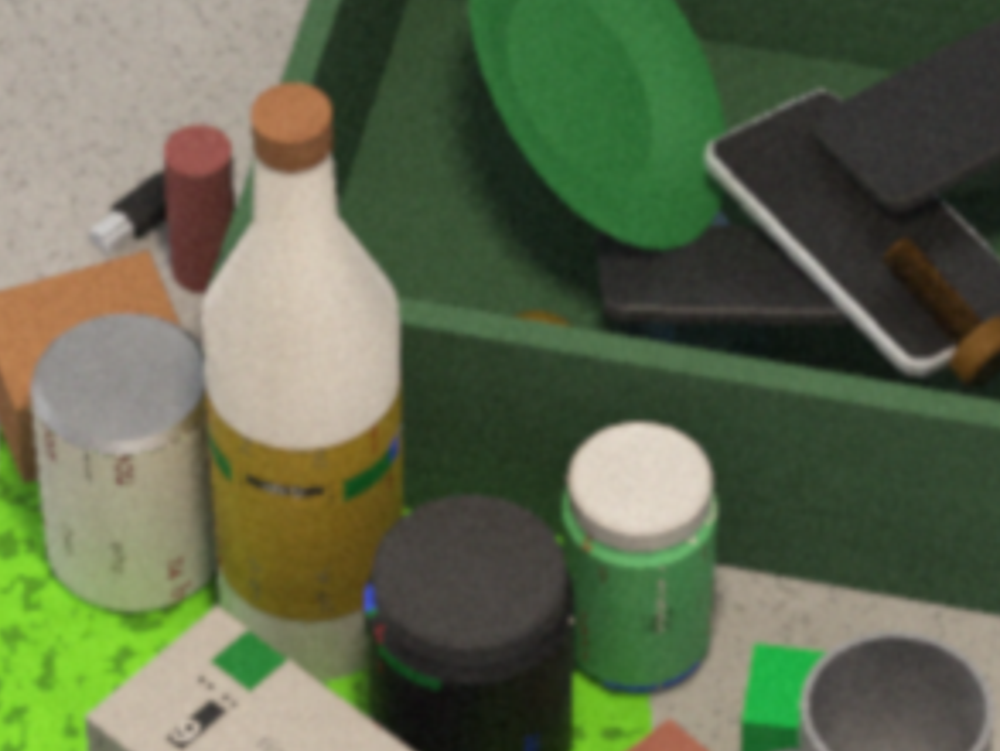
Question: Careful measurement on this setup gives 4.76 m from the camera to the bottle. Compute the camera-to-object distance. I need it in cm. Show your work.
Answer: Depth = 476.0 cm (your figure)
No estimate is needed, so the answer is 476.0 cm.
